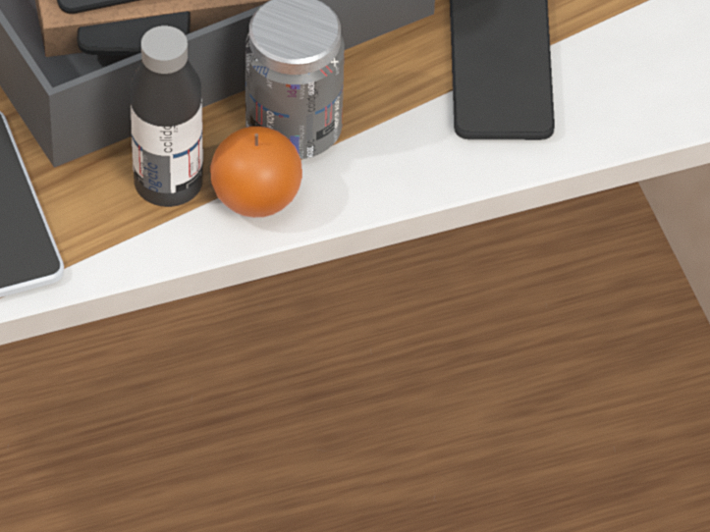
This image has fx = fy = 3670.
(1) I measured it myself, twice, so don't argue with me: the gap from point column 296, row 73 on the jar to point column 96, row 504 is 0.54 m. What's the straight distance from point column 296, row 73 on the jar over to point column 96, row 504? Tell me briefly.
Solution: 0.54 m
